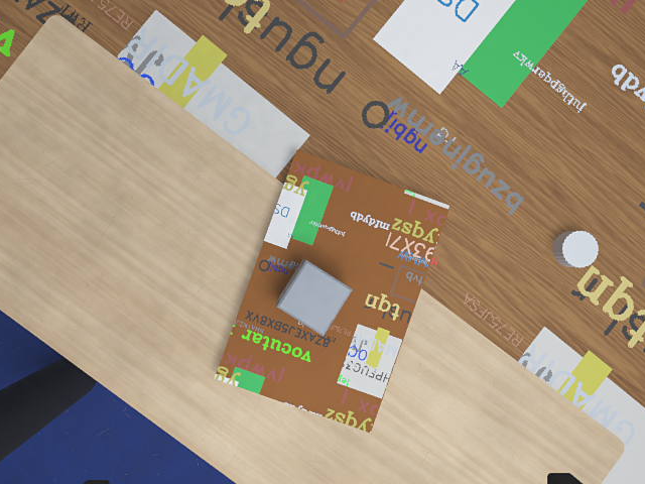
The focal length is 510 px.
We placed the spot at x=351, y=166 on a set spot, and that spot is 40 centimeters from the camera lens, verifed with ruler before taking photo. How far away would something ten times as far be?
400 centimeters

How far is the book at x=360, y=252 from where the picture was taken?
38.3 centimeters

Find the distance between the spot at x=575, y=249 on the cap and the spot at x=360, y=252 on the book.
16.8 centimeters

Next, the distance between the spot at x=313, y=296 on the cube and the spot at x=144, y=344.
14.1 centimeters

